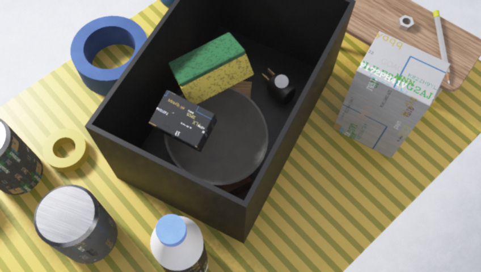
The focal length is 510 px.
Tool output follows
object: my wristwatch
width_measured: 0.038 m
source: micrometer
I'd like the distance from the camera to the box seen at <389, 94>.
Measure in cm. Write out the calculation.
Actual size: about 9.2 cm
Edge pixels: (353, 77), (424, 112)
Apparent size = sqrt((424 - 353)^2 + (112 - 77)^2) = 79 px
Distance = focal length * actual size / apparent size = 510 * 9.2 / 79 = 59.4 cm
